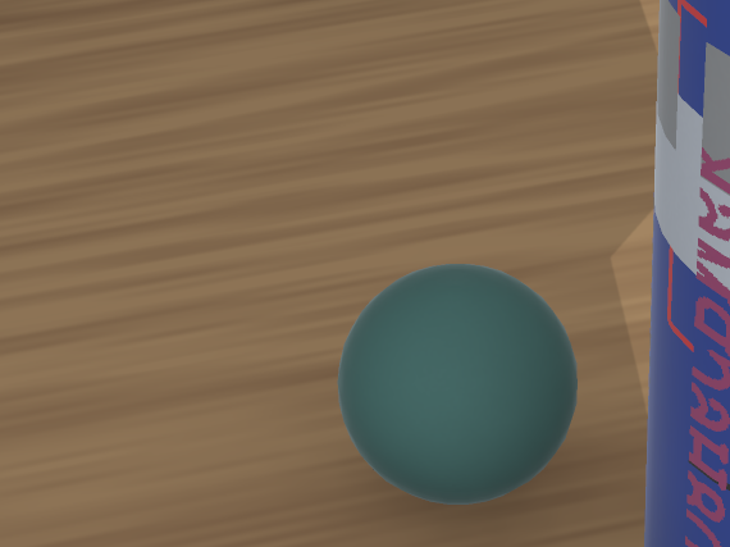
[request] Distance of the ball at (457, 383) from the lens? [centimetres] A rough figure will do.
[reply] 35 cm
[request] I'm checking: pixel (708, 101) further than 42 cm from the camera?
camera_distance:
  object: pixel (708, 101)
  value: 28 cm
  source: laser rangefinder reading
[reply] nope
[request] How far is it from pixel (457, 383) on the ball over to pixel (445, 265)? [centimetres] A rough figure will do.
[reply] 2 cm
